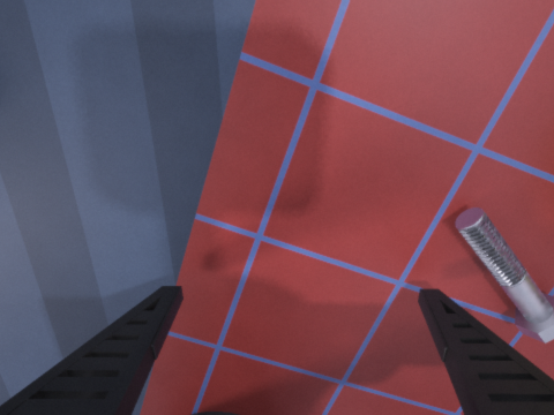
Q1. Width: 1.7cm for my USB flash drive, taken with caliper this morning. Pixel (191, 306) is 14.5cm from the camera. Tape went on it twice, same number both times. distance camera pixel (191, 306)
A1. 14.5cm

